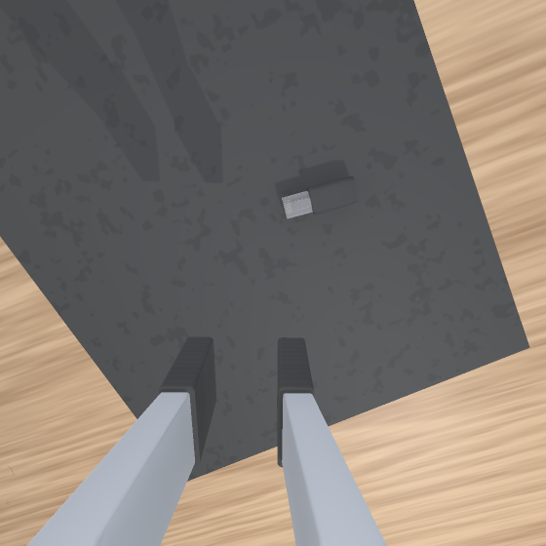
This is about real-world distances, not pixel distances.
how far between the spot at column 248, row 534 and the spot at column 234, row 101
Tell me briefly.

My estimate is 0.323 m.

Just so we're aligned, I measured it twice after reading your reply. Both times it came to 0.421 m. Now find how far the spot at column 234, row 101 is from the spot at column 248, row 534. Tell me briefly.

Straight line: 0.421 m.

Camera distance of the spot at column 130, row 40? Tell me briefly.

Depth: 0.219 m.

